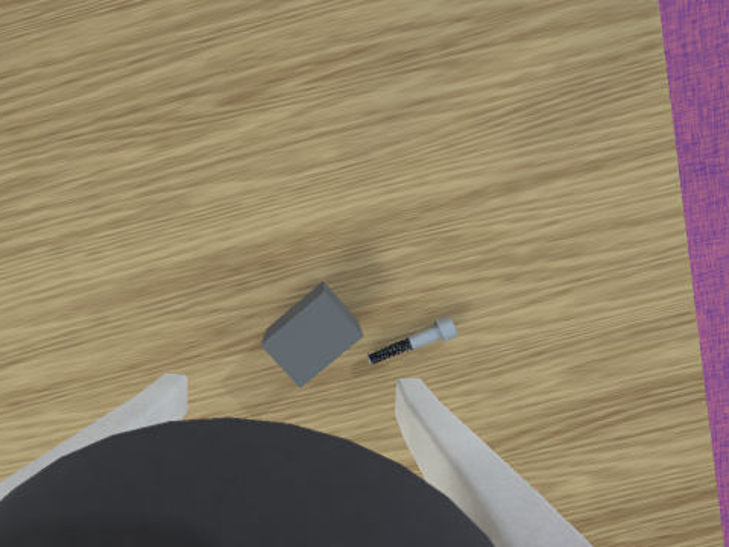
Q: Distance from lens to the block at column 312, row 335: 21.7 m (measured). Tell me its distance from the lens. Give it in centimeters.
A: 21.7 m can't be right. It looks like about 21.7 cm.
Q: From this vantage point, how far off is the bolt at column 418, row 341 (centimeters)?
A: It's roughly 24.2 cm from the lens.
